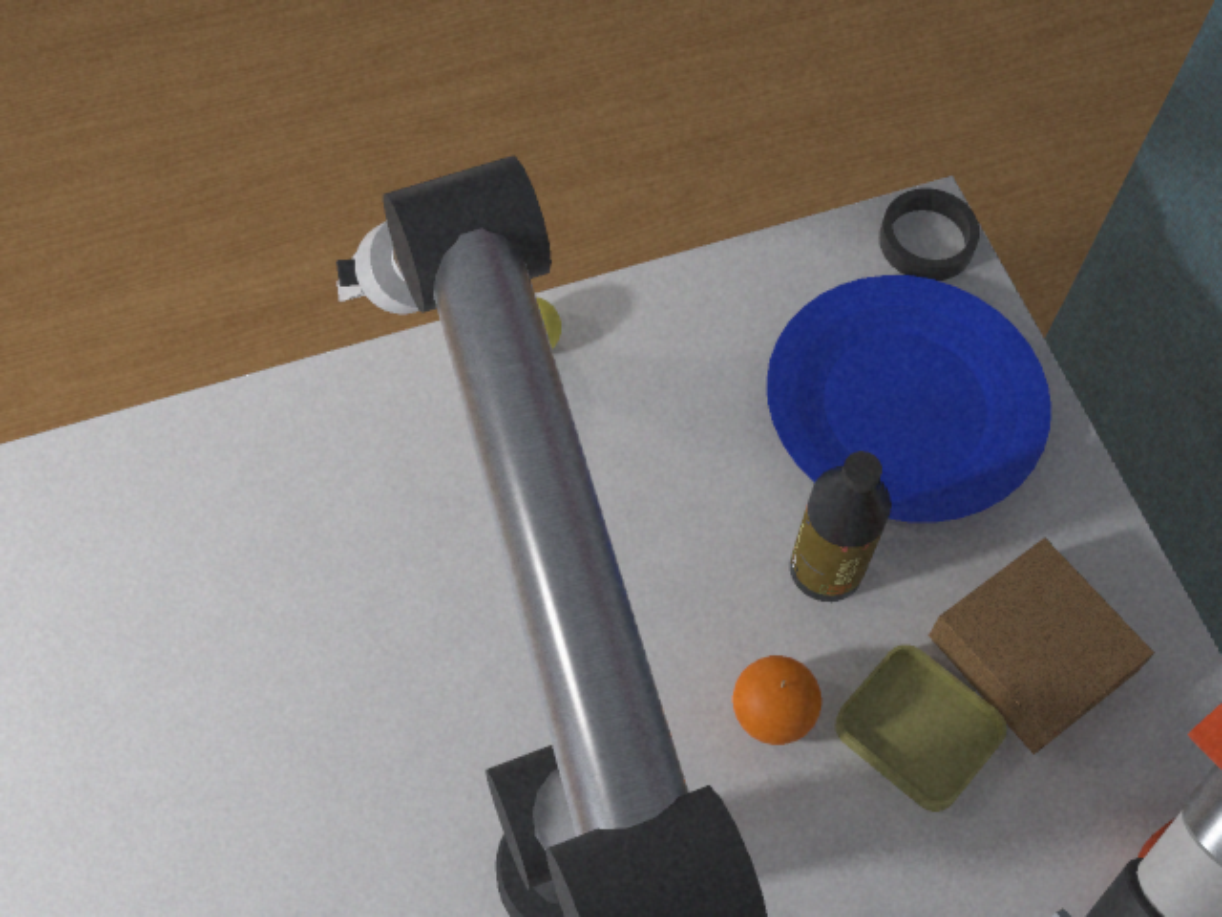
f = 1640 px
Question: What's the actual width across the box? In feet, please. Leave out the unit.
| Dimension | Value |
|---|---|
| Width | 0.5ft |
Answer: 0.5

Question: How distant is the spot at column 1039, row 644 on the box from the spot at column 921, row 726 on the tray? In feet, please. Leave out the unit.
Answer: 0.5

